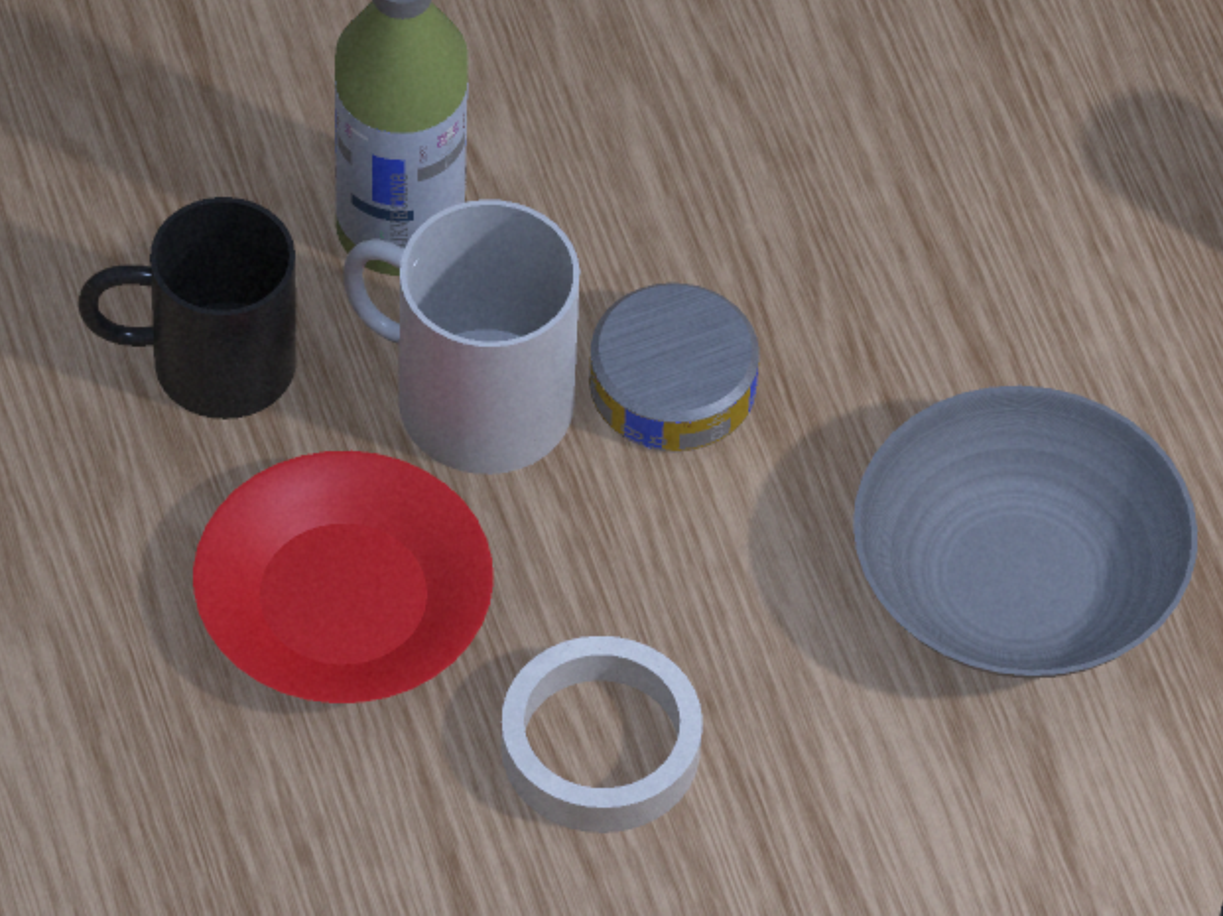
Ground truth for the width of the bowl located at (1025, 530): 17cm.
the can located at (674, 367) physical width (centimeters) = 8
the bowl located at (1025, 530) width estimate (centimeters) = 17
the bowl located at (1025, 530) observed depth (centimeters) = 351
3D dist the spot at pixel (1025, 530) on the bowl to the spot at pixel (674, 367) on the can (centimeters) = 20
